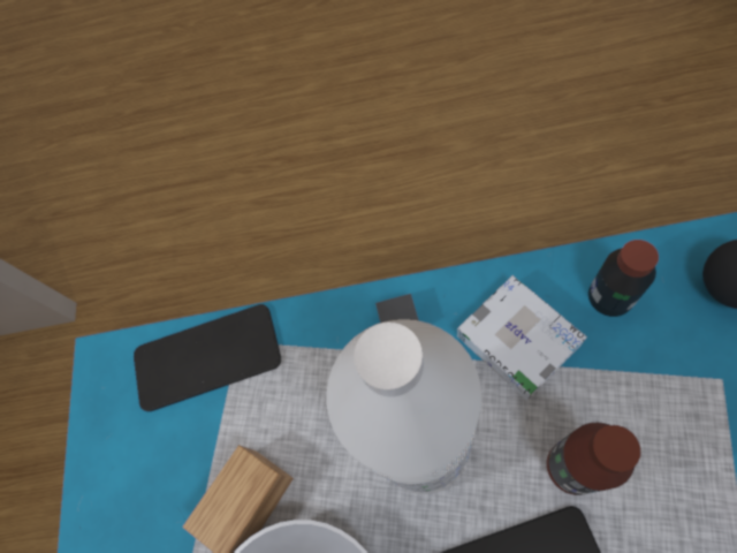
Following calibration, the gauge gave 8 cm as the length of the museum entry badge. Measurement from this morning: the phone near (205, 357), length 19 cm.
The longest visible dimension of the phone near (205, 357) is 19 cm.
